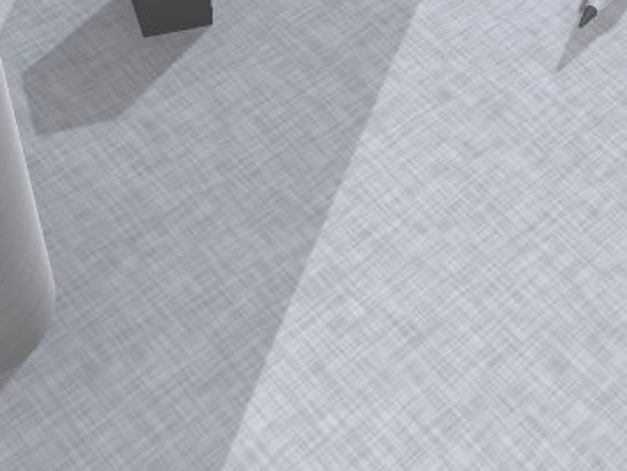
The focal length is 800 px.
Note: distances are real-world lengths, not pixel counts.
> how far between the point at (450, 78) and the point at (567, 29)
~5.5cm
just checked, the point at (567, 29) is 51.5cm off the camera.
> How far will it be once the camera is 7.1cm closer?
That would be 44.4cm.
